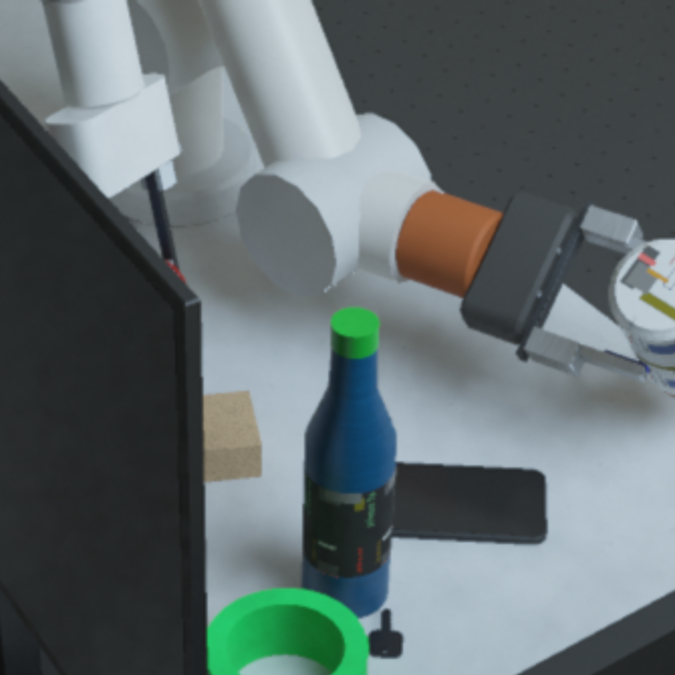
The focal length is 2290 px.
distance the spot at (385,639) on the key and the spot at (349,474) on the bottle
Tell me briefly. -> 0.13 meters or so.
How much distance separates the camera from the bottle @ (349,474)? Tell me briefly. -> Approximately 1.46 meters.
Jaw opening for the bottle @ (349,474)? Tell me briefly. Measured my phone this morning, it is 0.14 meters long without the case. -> The bottle @ (349,474): about 0.06 meters.
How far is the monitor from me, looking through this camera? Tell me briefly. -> Roughly 1.24 meters from the viewpoint.
